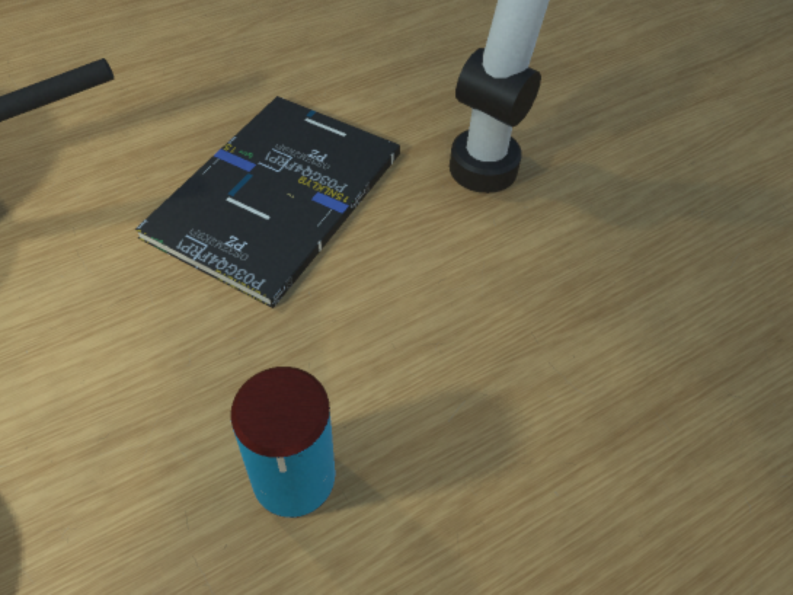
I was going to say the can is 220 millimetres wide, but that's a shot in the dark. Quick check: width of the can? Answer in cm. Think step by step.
Depth ≈ 46.0 cm
Endpoints: (239, 445), (330, 438)
Size in the image = √((330 - 239)² + (445 - 438)²) = 91 px
Focal length ≈ 700 px
Actual size = depth · size in the image / focal length = 46.0 · 91 / 700 = 6.0 cm
